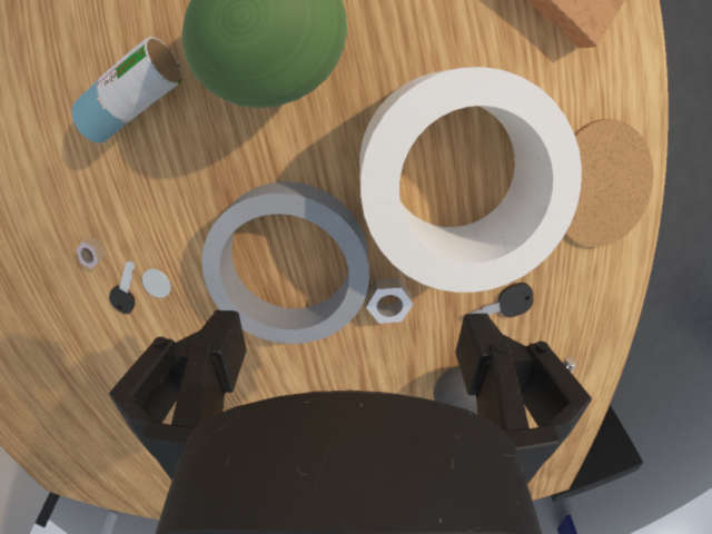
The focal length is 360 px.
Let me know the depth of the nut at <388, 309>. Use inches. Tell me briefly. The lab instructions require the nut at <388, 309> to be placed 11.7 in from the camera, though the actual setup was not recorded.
Estimated at 9.4 in.
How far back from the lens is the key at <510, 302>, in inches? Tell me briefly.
Approximately 9.4 in.
